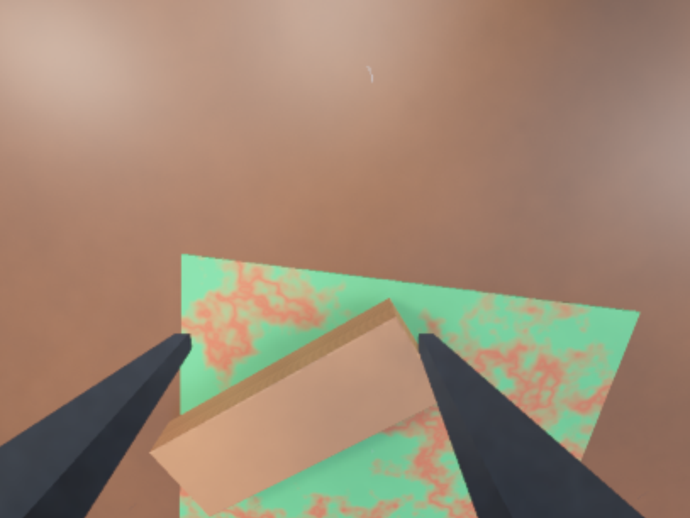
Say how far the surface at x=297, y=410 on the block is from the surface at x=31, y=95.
0.227 m.
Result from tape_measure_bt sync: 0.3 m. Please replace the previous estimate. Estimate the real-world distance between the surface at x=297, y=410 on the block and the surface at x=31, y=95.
0.3 m.
